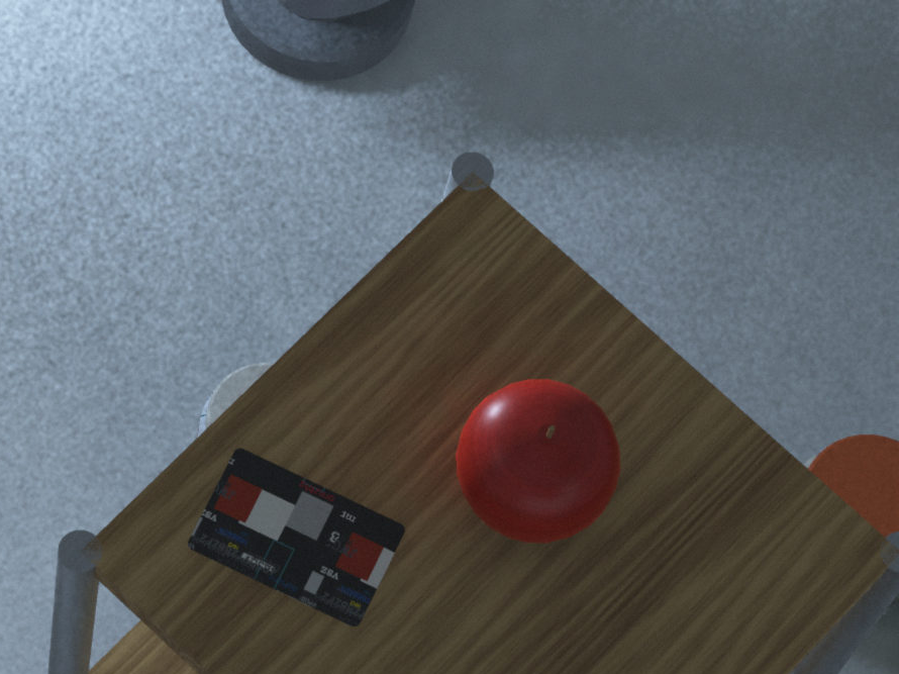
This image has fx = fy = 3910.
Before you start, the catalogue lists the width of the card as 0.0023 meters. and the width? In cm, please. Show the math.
0.0023 meters can't be right, so I'll go by the picture.
Distance from the camera: about 177.3 cm
Opposite edges: (272, 587), (320, 486)
Apparent size = sqrt((320 - 272)^2 + (587 - 486)^2) = 112 px
Physical size = distance from the camera * apparent size / focal length = 177.3 * 112 / 3910 = 5.1 cm
